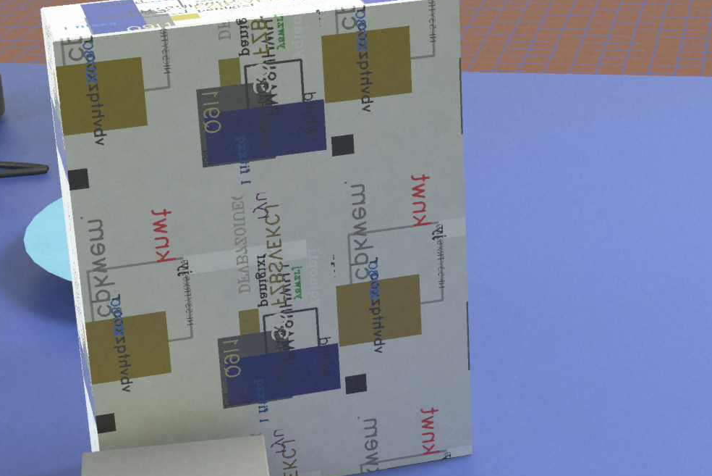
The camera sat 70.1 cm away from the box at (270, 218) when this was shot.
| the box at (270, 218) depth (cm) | 70.1 |
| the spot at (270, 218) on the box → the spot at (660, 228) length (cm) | 33.2 |
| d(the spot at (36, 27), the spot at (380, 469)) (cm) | 307.9 |
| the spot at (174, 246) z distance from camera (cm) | 69.6 |
